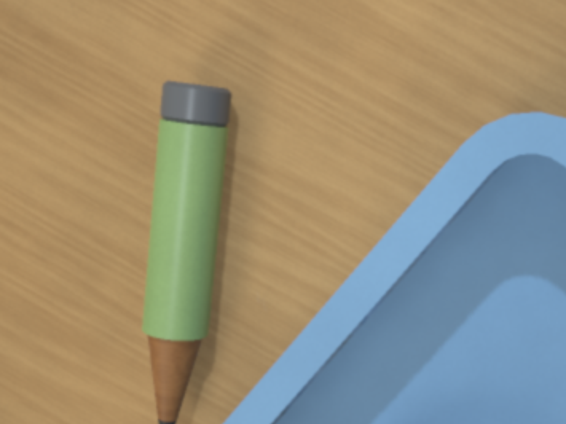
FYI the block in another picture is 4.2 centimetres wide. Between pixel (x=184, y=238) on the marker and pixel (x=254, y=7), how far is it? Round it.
Approximately 6 centimetres
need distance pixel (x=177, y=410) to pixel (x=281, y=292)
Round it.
Approximately 4 centimetres
